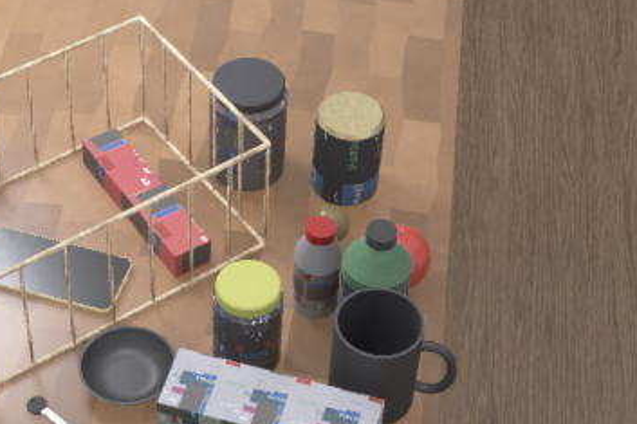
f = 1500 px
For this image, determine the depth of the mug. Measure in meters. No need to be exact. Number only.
1.5
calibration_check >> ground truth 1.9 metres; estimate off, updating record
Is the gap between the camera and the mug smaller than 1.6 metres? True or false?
False
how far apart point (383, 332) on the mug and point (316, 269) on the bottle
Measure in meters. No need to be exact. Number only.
0.1
